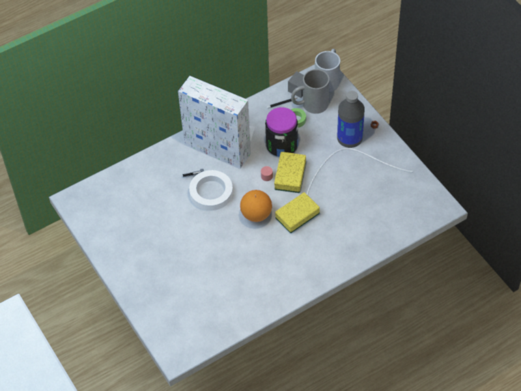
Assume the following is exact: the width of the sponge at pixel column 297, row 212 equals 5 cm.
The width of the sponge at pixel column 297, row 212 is 5 cm.
